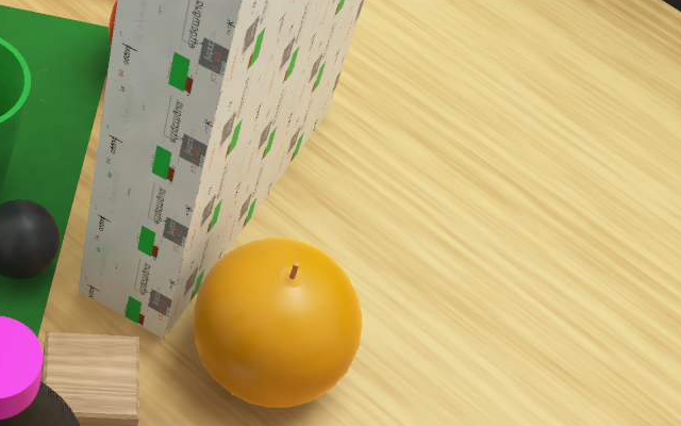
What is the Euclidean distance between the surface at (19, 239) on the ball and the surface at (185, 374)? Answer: around 10.5 centimetres
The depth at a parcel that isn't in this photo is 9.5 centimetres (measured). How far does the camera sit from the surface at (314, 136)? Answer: around 78.9 centimetres
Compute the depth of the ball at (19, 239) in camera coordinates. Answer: around 65.5 centimetres
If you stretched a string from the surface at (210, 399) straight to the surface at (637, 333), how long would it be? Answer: around 23.8 centimetres
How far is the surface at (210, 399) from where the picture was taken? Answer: around 66.7 centimetres
